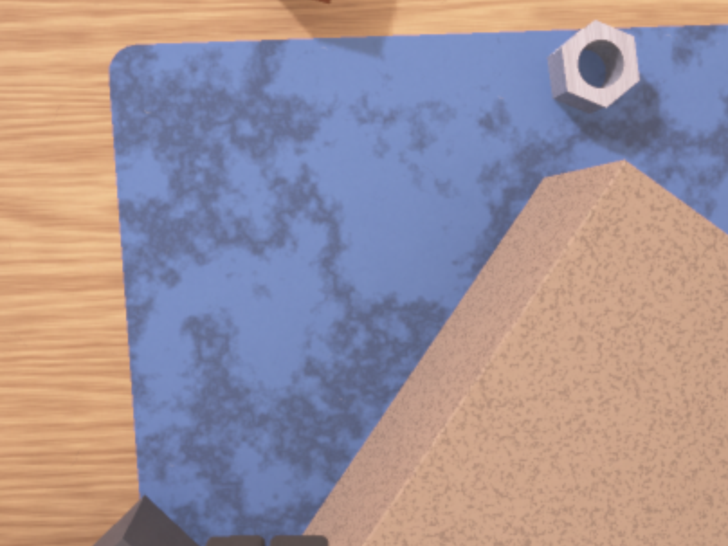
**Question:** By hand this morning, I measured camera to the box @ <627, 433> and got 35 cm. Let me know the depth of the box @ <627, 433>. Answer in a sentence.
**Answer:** That's 35 cm.

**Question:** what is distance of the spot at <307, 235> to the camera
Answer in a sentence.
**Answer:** That's 43 cm.

